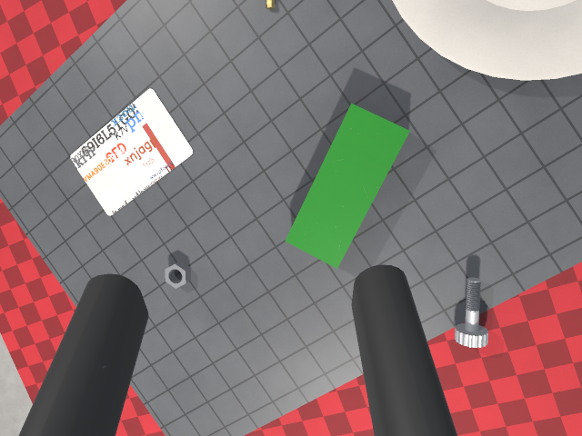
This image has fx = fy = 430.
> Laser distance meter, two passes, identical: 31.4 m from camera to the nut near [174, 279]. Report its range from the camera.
It looks closer to 31.4 centimeters, so I'd double-check that 31.4 m.
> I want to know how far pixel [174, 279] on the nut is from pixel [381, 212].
15.6 centimeters.
